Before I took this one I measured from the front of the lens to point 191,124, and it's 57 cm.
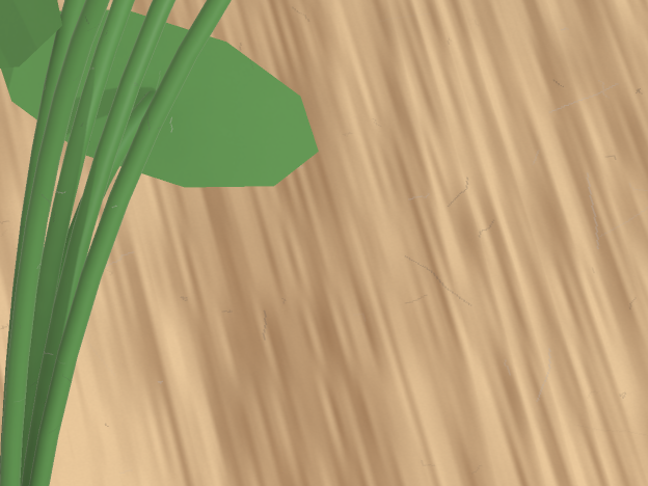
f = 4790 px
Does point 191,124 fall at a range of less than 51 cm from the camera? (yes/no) no
